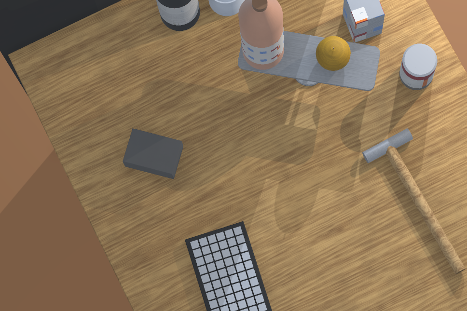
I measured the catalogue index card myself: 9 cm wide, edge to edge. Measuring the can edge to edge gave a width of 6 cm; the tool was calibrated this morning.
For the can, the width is 6 cm.
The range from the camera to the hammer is 284 cm.
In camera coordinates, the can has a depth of 283 cm.
